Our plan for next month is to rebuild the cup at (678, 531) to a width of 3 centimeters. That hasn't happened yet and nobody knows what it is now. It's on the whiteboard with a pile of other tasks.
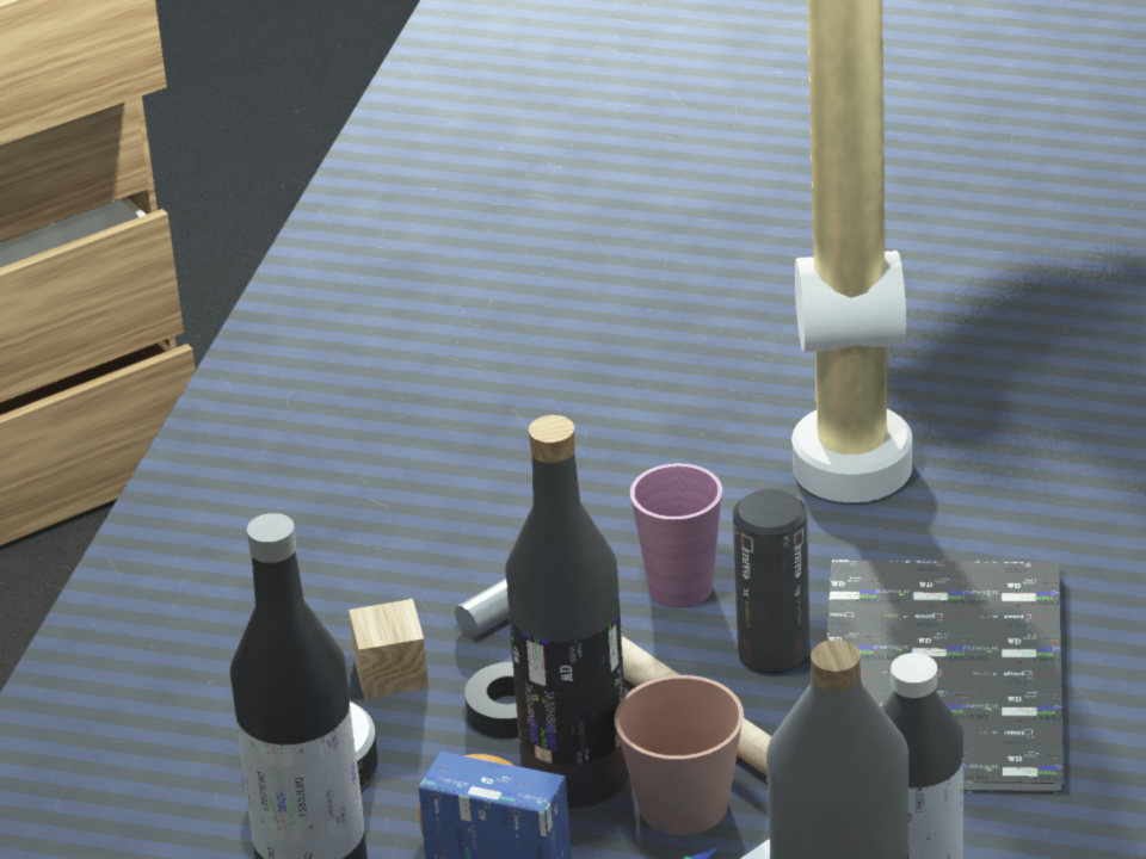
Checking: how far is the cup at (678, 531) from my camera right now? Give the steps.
True size ≈ 5.7 cm
Opposite edges: (639, 536), (716, 536)
Apparent size = 716 − 639 = 77 px
Focal length ≈ 3980 px
Distance = focal length × true size / apparent size = 3980 × 5.7 / 77 = 294.6 cm
